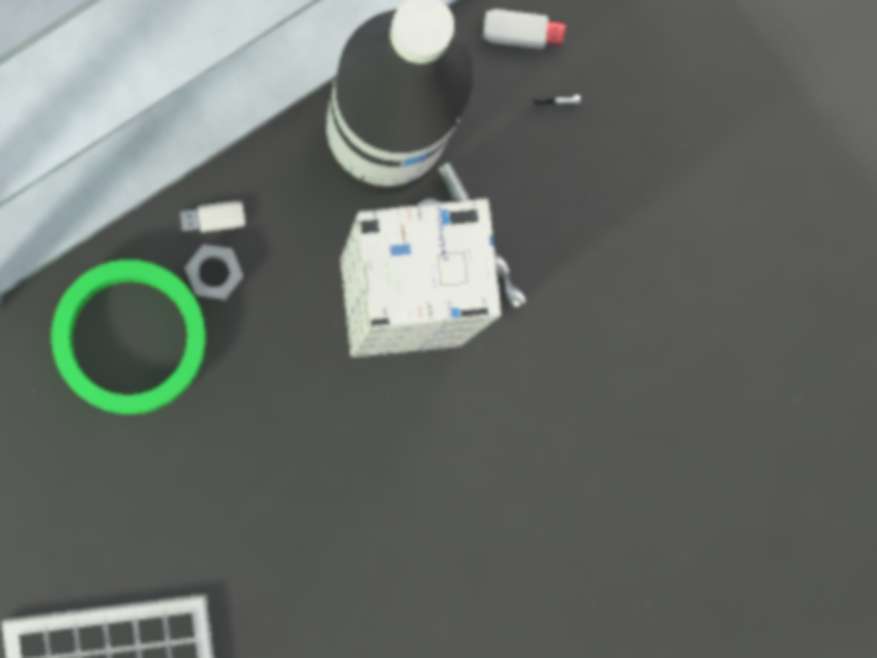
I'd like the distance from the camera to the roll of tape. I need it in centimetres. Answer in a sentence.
It's about 126.4 centimeters away.
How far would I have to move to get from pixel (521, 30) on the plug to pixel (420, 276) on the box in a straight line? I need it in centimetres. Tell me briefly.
About 28.3 centimeters, straight-line.
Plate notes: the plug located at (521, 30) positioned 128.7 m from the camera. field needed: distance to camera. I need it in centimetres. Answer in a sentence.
Roughly 128.7 centimeters. The 128.7 m figure must have the wrong number or unit.
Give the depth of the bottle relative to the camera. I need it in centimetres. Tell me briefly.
Roughly 106.9 centimeters.
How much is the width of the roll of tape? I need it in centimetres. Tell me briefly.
The roll of tape: about 9.7 centimeters.
